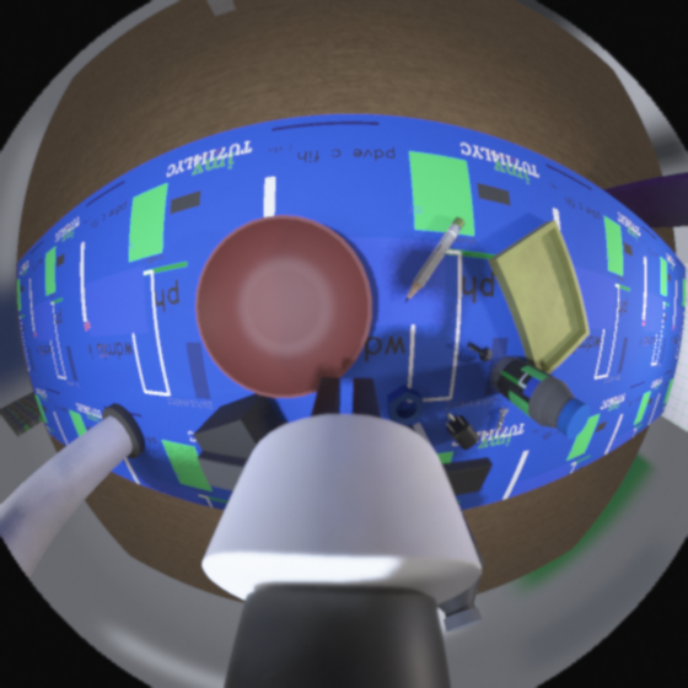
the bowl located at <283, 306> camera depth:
211 millimeters.
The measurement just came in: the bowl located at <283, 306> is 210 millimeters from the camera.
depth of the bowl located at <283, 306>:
210 millimeters.
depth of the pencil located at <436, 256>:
193 millimeters.
